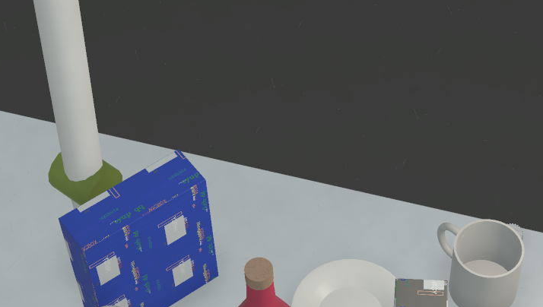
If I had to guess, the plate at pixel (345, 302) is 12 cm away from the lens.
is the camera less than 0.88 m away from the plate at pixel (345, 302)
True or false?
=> False
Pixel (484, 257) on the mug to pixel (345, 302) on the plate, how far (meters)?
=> Measured point to point, pixel (484, 257) on the mug and pixel (345, 302) on the plate are 0.19 m apart.
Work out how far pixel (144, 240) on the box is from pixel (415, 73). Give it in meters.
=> Measured in 3D, the distance from pixel (144, 240) on the box to pixel (415, 73) is 1.45 m.
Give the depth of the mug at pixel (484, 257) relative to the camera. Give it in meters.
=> The z-distance from the camera to the mug at pixel (484, 257) is 1.74 m.
